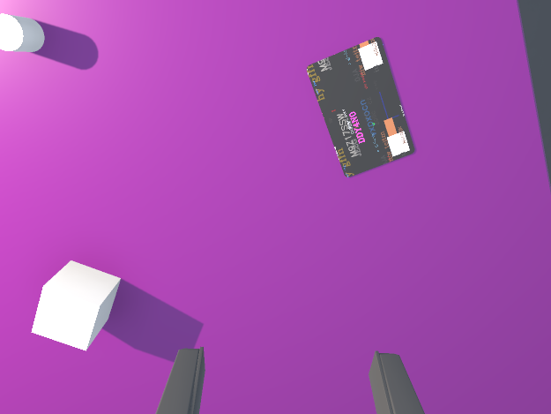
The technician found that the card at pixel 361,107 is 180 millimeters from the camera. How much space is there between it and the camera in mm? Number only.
180
